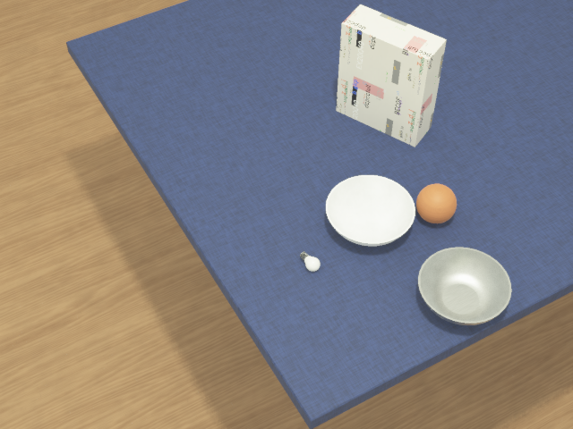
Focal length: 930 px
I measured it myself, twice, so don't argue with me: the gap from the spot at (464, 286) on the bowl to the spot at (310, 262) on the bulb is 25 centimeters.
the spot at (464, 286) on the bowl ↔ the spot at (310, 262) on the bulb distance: 25 centimeters
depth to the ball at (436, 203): 154 centimeters
